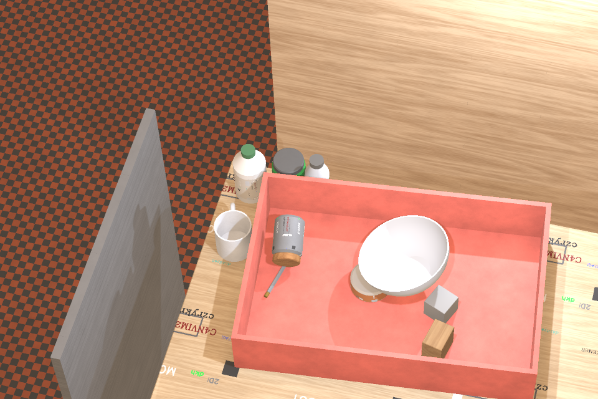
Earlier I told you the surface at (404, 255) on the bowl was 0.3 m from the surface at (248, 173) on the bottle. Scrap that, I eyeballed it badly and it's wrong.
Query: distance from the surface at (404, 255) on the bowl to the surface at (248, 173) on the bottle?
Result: 0.37 m
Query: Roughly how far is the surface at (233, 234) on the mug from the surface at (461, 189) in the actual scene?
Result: 0.82 m
